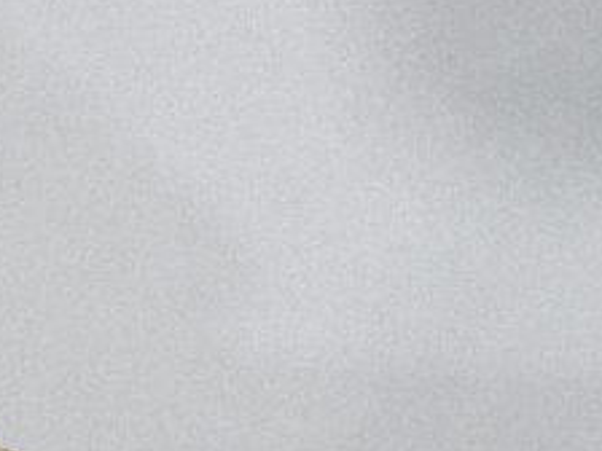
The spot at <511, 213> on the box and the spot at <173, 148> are 25 mm apart.
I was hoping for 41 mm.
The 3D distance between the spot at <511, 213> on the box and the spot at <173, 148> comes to 25 mm.
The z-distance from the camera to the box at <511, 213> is 95 mm.
